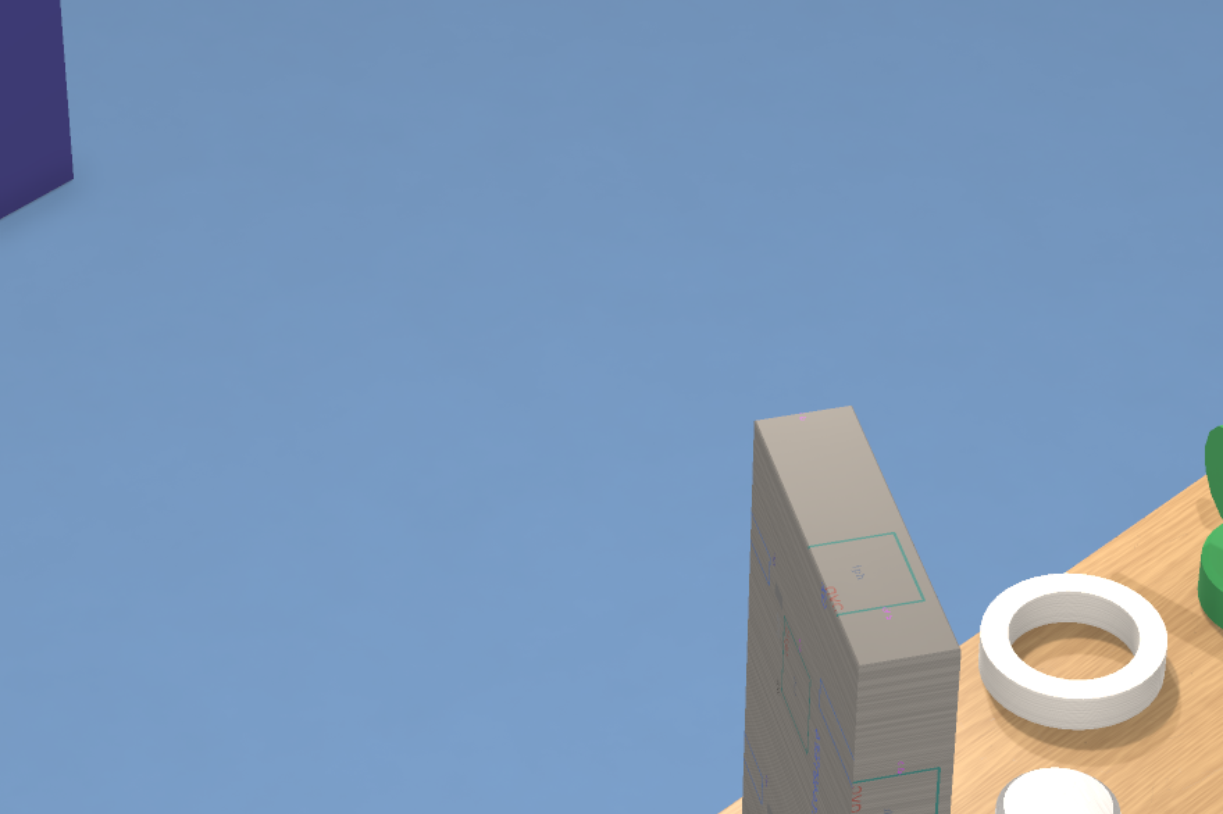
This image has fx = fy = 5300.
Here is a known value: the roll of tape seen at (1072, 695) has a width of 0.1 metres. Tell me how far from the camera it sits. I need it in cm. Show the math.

True size = 10.0 cm (your figure)
Edge pixels: (979, 651), (1166, 651)
Size in the image = 1166 - 979 = 187 px
Distance = focal length * true size / size in the image = 5300 * 10.0 / 187 = 283.4 cm
